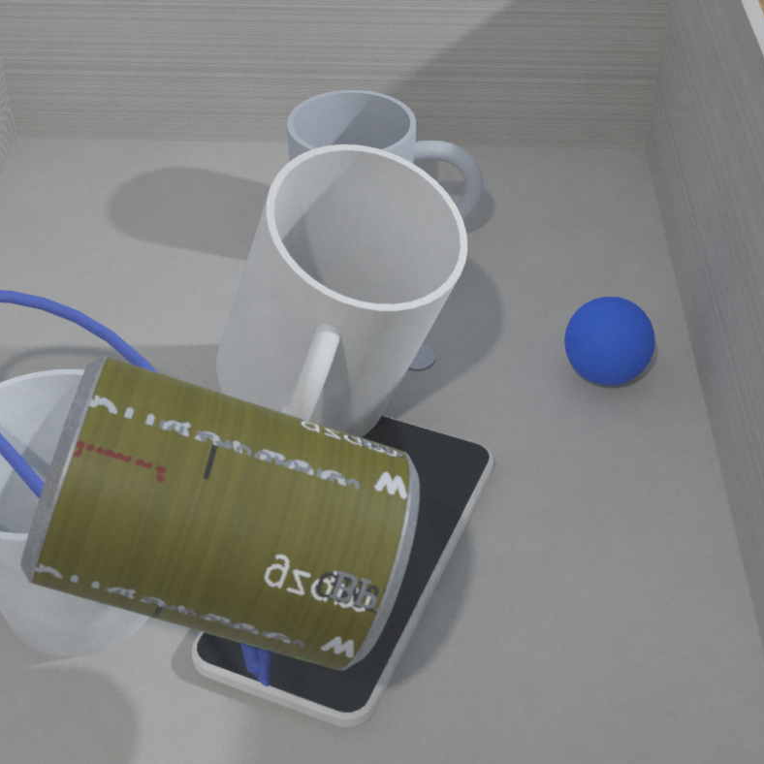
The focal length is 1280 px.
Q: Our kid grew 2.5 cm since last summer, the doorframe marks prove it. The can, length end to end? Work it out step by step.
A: Depth: about 37.7 cm
Edges: (50, 463), (402, 576)
Size in pixels = sqrt((402 - 50)^2 + (576 - 463)^2) = 370 px
Real size = depth * size in pixels / focal length = 37.7 * 370 / 1280 = 10.9 cm
